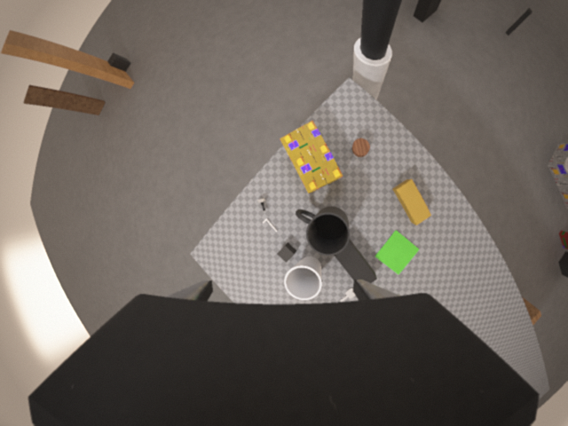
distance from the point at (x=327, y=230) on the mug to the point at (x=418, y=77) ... 137.3 centimetres
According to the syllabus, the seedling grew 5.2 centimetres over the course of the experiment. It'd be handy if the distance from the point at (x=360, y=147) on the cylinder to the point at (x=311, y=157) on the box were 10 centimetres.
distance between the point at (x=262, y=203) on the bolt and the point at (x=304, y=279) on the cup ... 20 centimetres
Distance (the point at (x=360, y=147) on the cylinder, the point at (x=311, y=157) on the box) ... 10.7 centimetres
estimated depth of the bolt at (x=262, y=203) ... 53.2 centimetres
